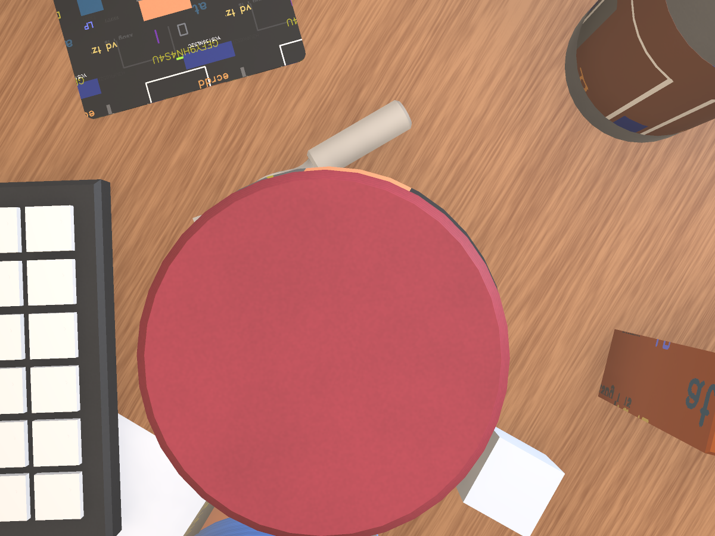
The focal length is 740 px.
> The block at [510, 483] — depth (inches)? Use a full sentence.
The camera sees the block at [510, 483] at a depth of 10 inches.
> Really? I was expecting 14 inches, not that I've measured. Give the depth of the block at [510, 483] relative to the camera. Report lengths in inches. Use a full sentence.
The block at [510, 483] sits 10 inches from the camera.
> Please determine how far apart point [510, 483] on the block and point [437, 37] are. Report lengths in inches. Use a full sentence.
In the real scene, point [510, 483] on the block and point [437, 37] are separated by 6.5 inches, point to point.
